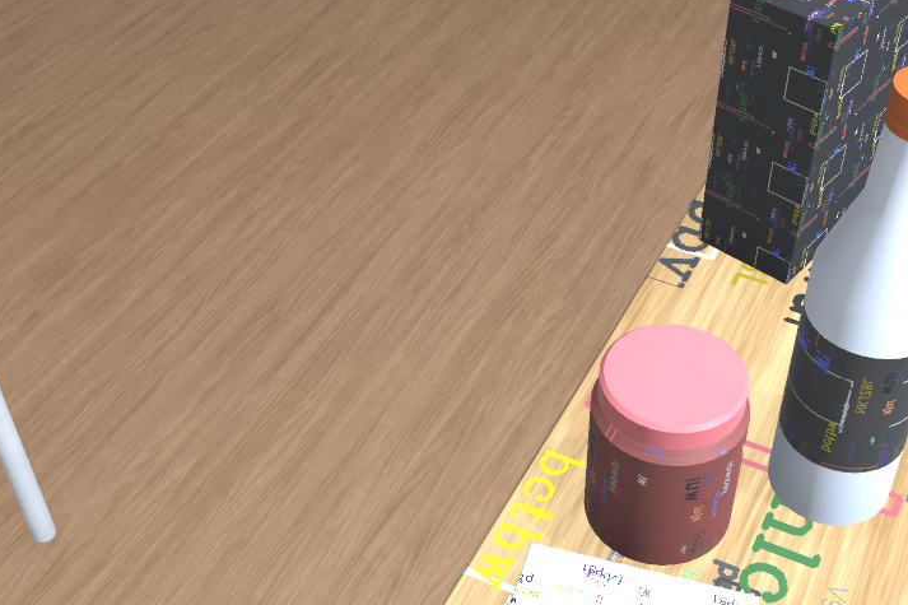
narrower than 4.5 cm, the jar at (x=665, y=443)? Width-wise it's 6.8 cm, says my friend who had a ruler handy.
no
